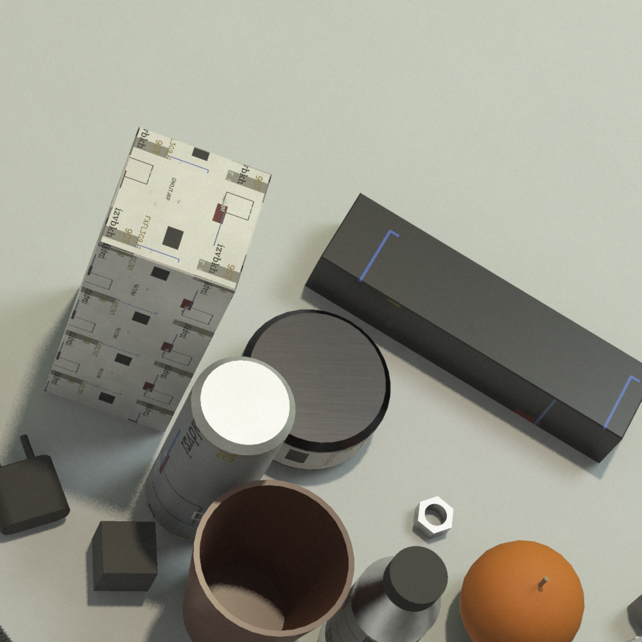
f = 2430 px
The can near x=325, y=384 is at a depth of 1.32 m.
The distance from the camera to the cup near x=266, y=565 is 1.3 m.
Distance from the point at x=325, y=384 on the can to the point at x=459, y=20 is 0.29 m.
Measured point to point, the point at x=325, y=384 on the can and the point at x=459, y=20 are 0.29 m apart.
